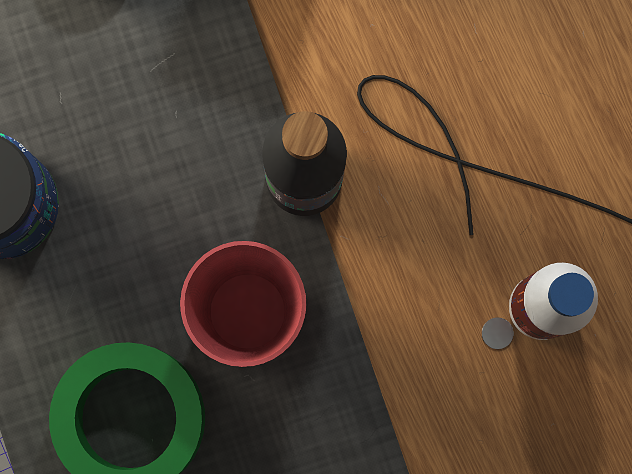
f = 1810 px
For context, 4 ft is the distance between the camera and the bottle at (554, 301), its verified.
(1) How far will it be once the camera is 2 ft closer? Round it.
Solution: 2 ft
